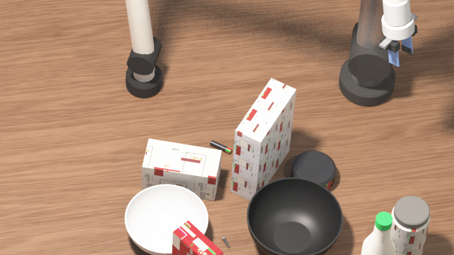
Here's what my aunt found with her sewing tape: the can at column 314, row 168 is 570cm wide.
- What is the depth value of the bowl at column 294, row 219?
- 393cm
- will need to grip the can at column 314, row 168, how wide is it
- Roughly 8cm. The 570cm figure must have the wrong number or unit.
